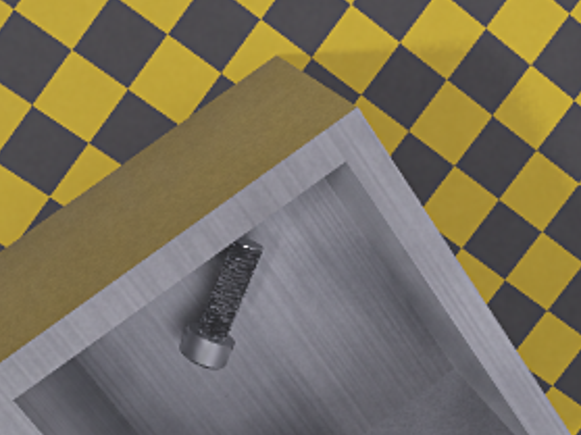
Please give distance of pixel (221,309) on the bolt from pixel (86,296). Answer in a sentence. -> A straight line from pixel (221,309) on the bolt to pixel (86,296) would be 67 mm long.
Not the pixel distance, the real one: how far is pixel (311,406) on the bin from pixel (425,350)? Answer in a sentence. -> The segment joining pixel (311,406) on the bin and pixel (425,350) has a length of 33 mm.
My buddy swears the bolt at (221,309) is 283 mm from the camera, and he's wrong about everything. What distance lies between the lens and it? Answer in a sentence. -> The z-distance from the camera to the bolt at (221,309) is 267 mm.
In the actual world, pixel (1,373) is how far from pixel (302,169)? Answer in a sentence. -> Taking depth into account, pixel (1,373) and pixel (302,169) are 66 mm apart.
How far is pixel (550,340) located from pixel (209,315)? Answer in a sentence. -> A straight line from pixel (550,340) to pixel (209,315) would be 98 mm long.
